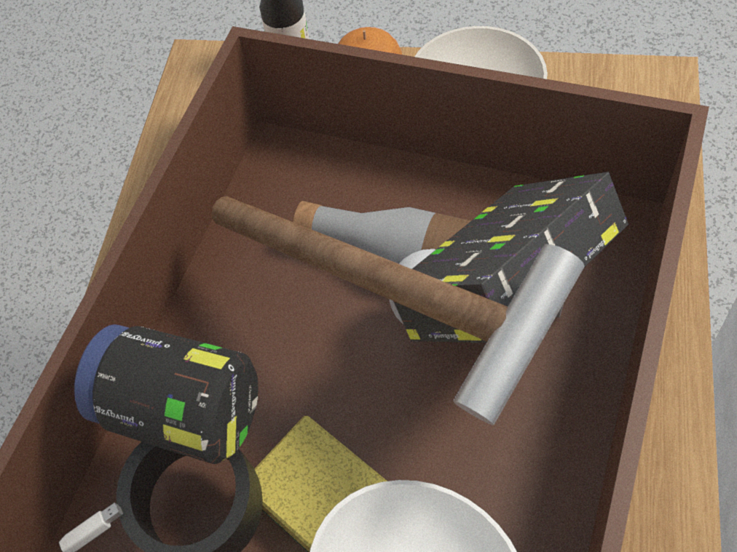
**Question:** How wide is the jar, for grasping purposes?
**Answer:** About 7.3 cm.

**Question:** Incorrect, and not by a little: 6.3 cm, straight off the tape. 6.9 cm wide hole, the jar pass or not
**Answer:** Yes.

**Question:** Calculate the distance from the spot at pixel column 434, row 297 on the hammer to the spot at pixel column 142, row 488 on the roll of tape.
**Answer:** About 22.4 cm.

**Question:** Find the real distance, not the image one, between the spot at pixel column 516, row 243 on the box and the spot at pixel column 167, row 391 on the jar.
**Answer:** About 21.3 cm.

